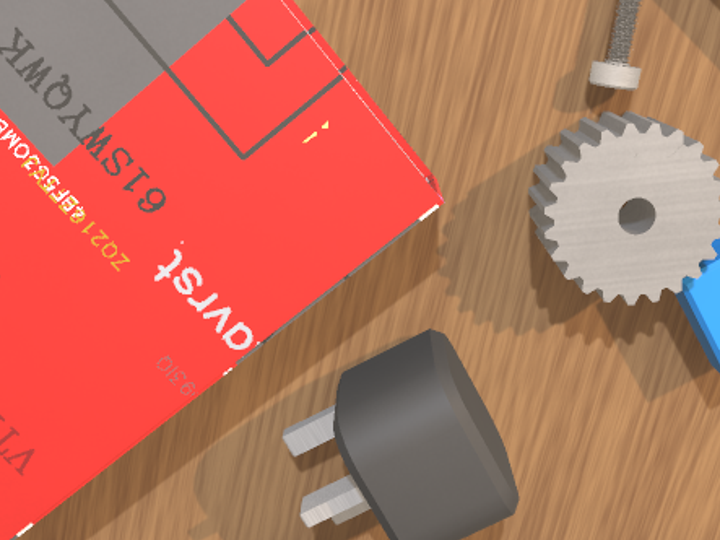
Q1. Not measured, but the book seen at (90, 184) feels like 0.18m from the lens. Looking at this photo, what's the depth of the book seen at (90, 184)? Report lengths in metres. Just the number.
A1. 0.206

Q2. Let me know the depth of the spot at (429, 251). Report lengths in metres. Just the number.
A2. 0.239

